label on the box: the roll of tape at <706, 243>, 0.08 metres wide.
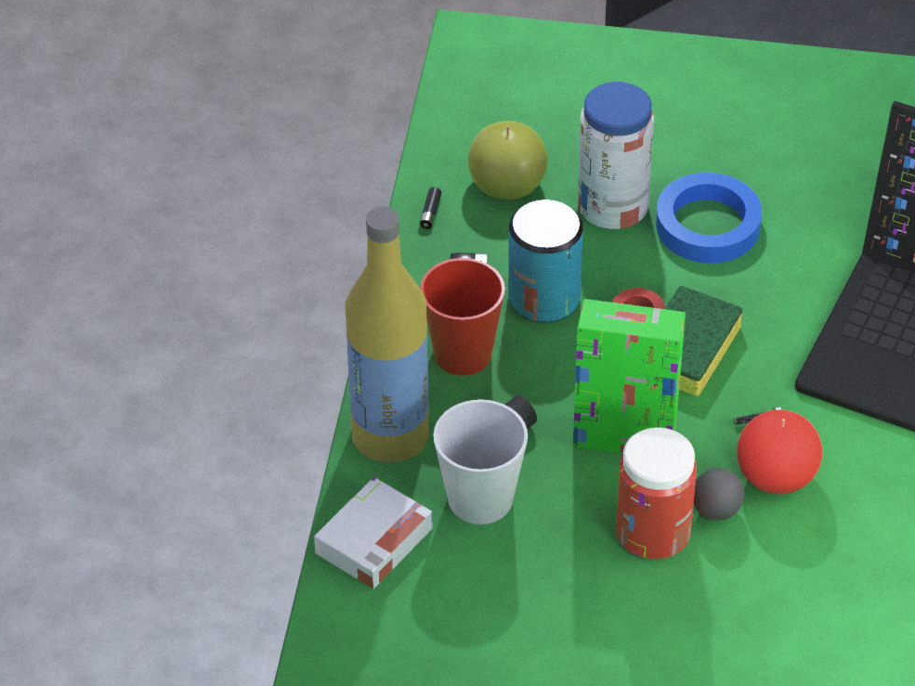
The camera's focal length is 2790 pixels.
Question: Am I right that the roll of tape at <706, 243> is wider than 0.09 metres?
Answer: no

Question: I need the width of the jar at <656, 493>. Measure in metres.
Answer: about 0.05 metres

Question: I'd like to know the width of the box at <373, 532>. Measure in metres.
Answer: about 0.07 metres

